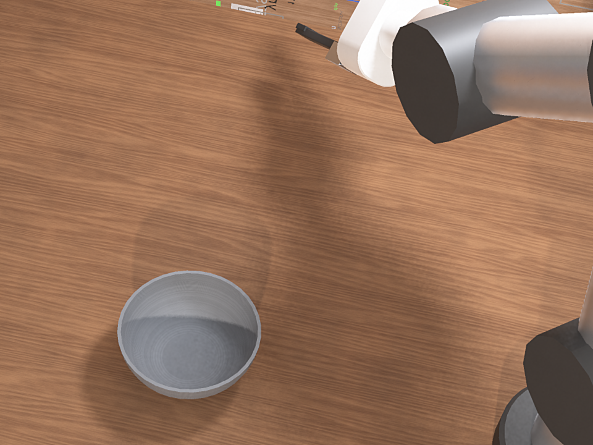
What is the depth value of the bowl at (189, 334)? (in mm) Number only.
1045

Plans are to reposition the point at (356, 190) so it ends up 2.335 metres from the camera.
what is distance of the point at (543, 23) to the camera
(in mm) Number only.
788

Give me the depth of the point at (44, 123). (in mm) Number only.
1195

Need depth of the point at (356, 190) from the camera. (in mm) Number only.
1174

